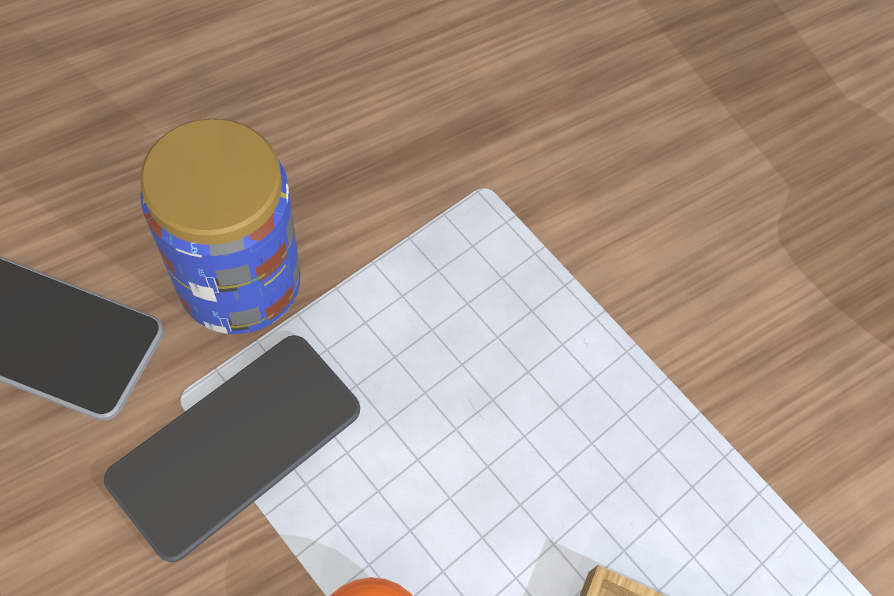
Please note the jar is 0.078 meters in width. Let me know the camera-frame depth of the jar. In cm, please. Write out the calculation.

True size = 7.8 cm (from the question)
Edge pixels: (160, 252), (289, 198)
Size in pixels = sqrt((289 - 160)**2 + (252 - 198)**2) = 140 px
Focal length ~ 980 px
Distance = focal length * true size / size in pixels = 980 * 7.8 / 140 = 54.6 cm
